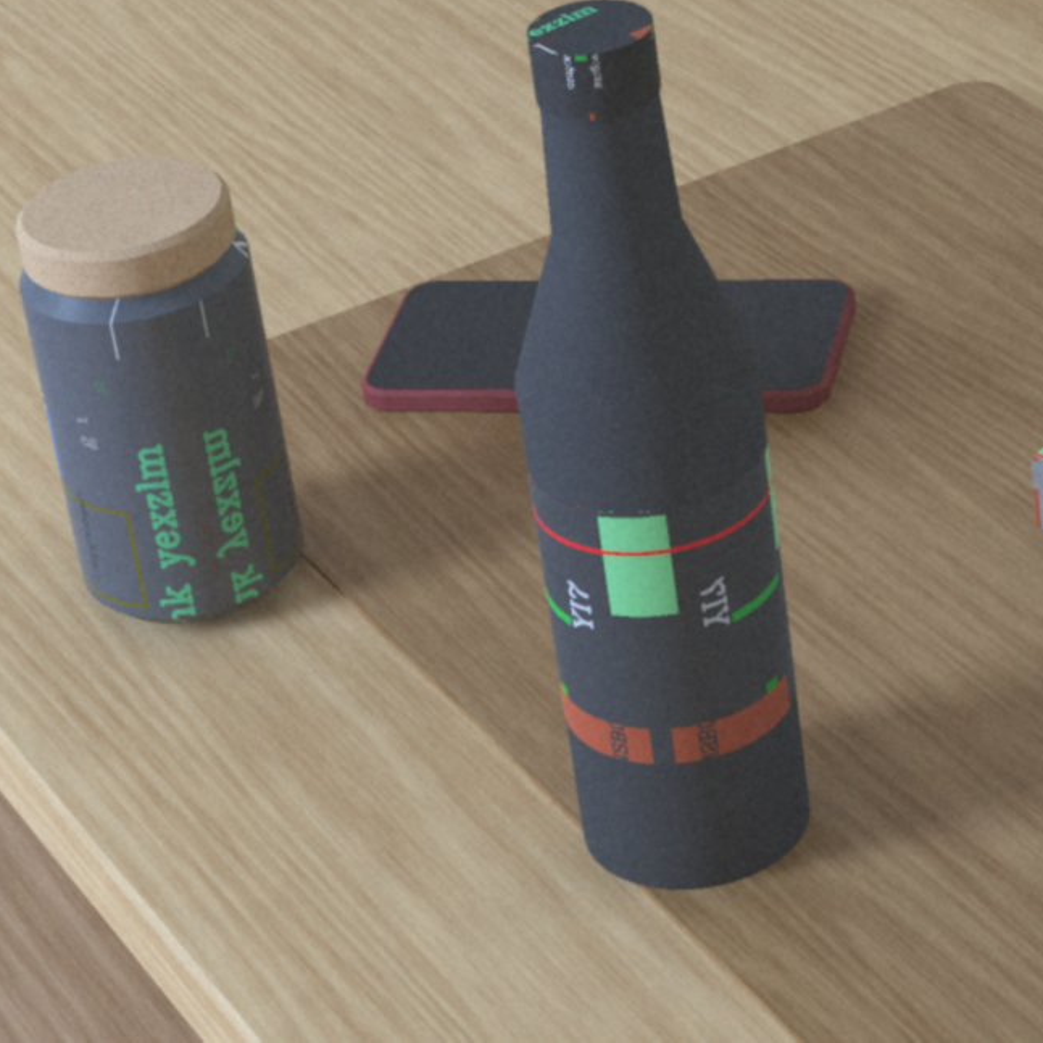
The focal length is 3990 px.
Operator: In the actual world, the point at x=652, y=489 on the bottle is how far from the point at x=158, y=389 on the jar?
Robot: 0.205 m
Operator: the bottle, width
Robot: 0.059 m
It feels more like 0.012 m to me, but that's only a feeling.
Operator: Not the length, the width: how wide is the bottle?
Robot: 0.059 m
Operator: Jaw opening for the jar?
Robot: 0.064 m
